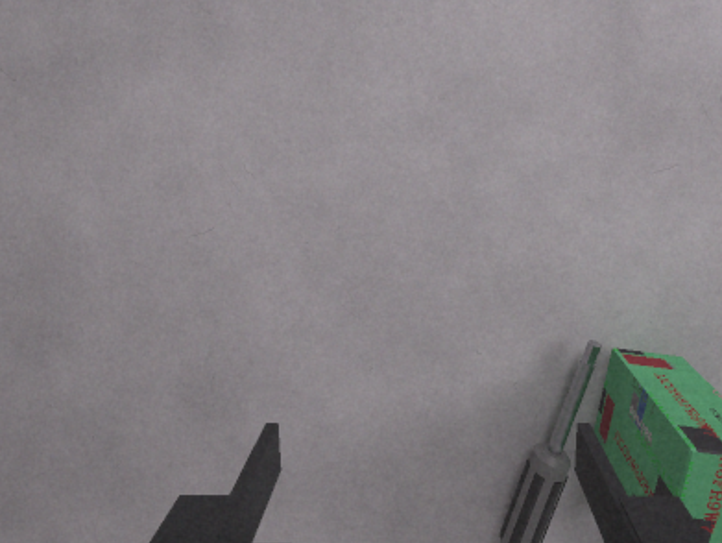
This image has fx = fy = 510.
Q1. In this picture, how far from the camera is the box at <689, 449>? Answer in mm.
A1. About 173mm

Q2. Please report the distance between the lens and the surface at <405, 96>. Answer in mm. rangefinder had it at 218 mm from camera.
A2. 218mm

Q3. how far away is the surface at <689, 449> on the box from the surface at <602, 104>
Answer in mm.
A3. About 138mm

